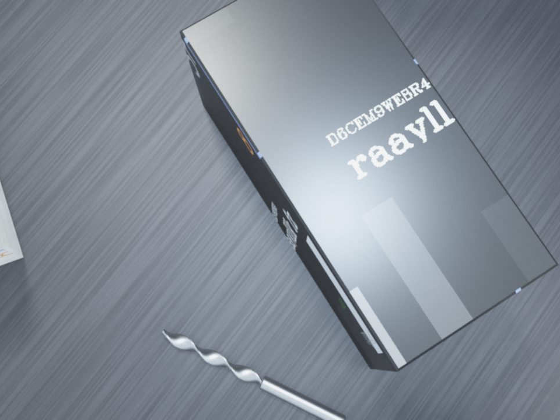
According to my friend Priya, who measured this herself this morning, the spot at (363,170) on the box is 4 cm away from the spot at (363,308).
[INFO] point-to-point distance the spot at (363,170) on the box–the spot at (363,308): 4 cm
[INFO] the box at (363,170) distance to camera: 21 cm
